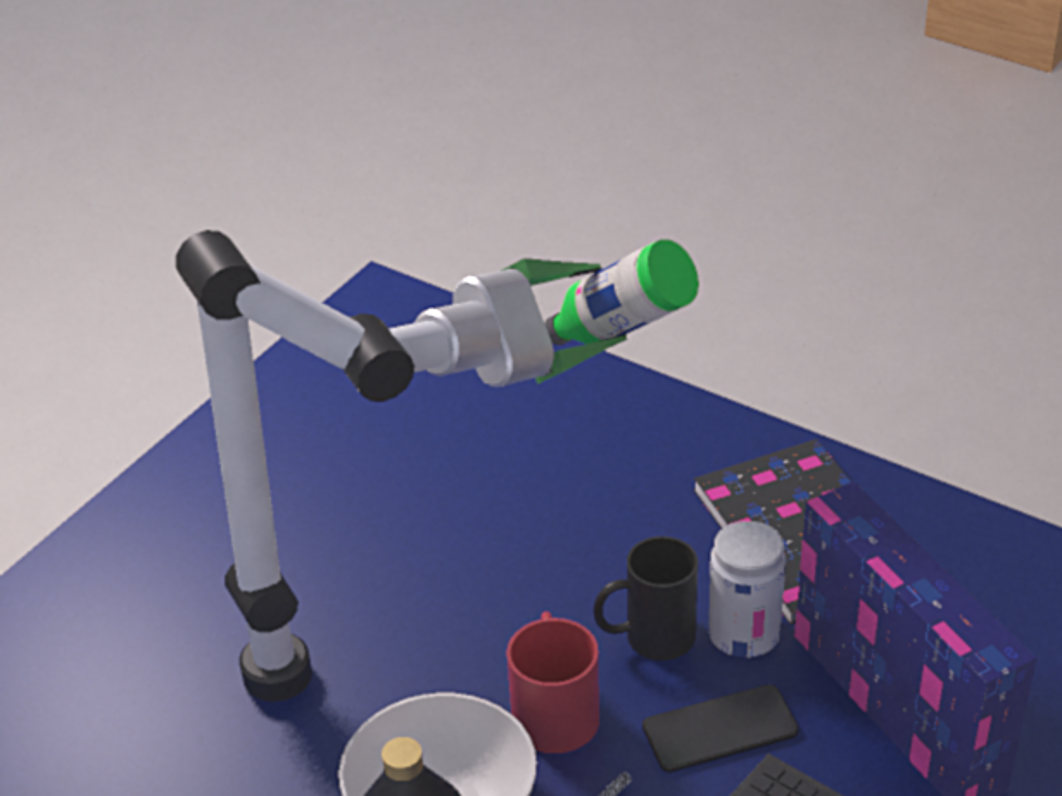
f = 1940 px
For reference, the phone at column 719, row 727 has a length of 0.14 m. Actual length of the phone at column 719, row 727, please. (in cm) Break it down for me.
Physical size = 14.0 cm (from the question)
So the length is 14.0 cm.
